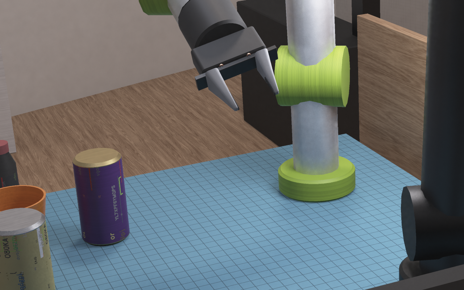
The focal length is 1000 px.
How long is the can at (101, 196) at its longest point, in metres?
The longest visible dimension of the can at (101, 196) is 0.13 metres.
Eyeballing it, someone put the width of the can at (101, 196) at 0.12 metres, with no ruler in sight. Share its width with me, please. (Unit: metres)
The span of the can at (101, 196) from edge to edge is 0.07 metres.
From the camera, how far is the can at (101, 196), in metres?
The depth at the can at (101, 196) is 1.33 metres.
